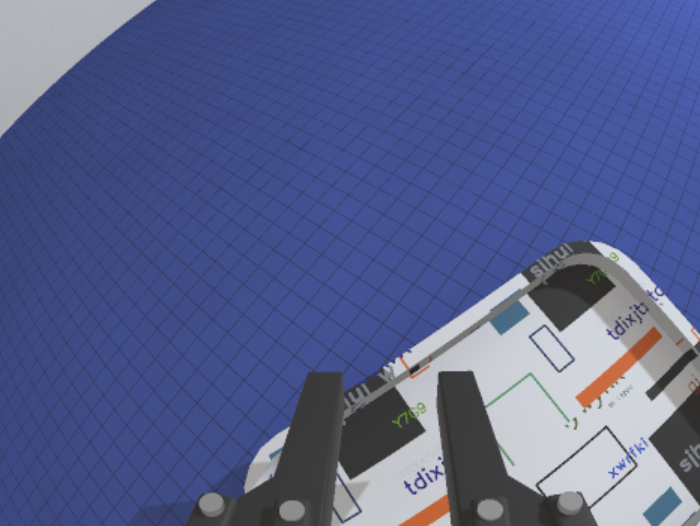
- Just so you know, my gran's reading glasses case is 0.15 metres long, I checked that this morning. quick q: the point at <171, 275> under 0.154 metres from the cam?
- No
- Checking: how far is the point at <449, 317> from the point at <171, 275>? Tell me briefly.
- Roughly 0.11 metres in a straight line.
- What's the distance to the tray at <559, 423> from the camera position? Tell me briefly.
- The camera is 0.124 metres from the tray at <559, 423>.
